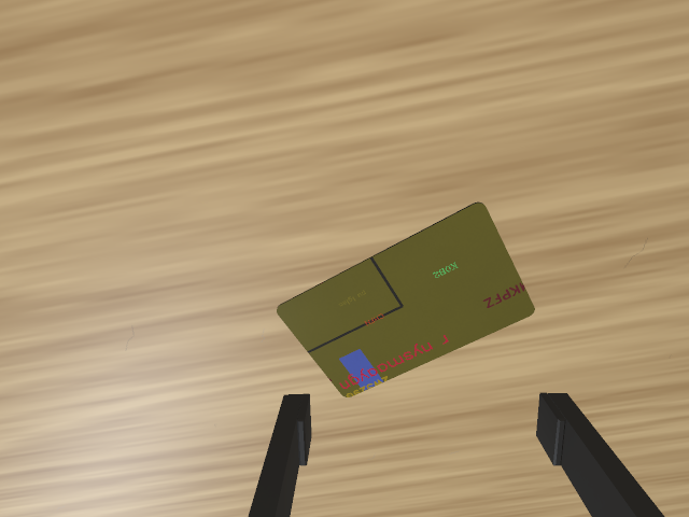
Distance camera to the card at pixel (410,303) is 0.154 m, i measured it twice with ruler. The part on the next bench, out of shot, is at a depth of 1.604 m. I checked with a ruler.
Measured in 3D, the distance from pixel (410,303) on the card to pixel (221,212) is 0.065 m.
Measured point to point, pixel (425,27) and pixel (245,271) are 0.085 m apart.
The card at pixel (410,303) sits 0.154 m from the camera.
